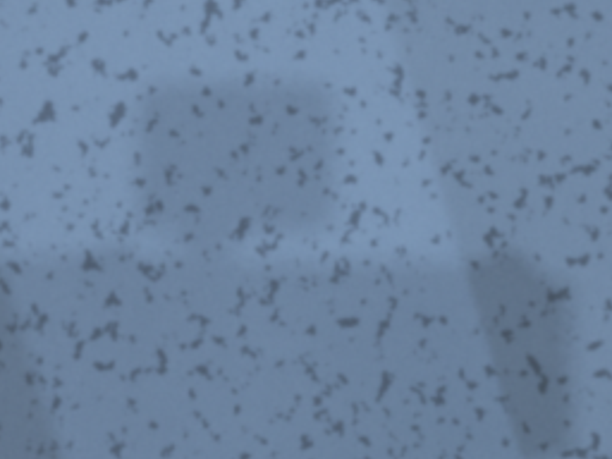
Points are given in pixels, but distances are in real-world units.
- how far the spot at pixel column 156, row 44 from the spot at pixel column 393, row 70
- 7.6 centimetres
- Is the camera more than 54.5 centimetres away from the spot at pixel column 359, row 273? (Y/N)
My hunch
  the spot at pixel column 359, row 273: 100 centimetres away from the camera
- N
